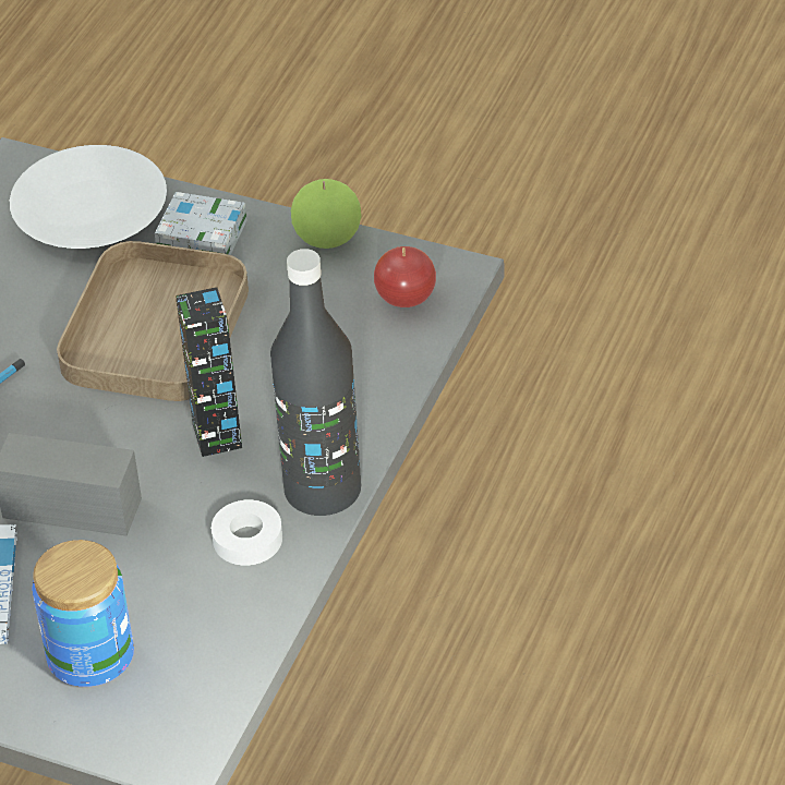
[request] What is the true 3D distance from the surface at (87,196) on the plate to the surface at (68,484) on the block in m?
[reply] The distance is about 0.49 m.
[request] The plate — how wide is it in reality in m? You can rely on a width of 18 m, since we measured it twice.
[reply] It looks closer to 0.17 m, so I'd double-check that 18 m.
